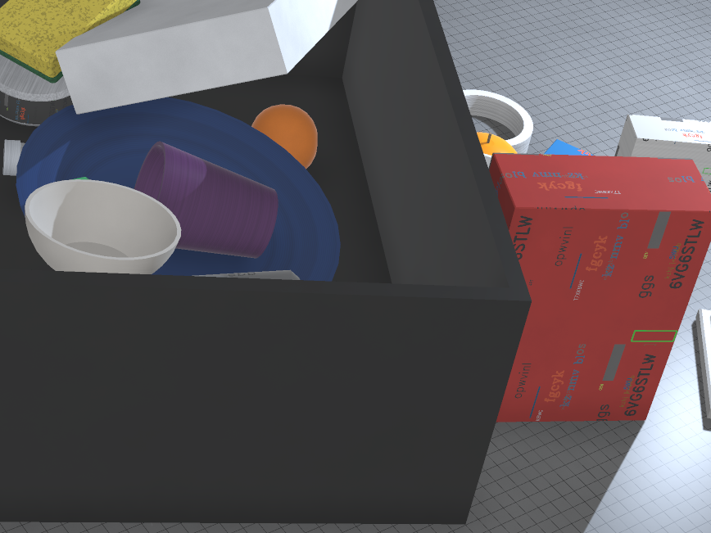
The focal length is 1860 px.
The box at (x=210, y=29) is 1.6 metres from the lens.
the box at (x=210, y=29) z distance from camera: 1.6 metres.
